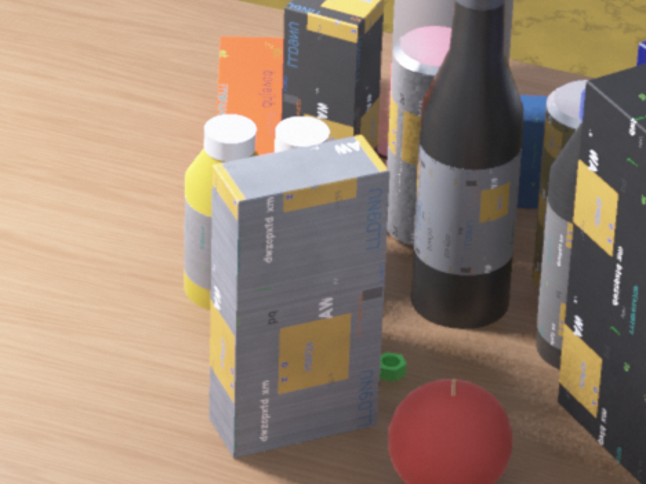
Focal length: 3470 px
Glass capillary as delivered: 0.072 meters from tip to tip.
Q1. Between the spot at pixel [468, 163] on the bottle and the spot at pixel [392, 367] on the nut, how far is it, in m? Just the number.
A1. 0.13

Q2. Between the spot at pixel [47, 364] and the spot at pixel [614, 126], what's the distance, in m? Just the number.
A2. 0.38

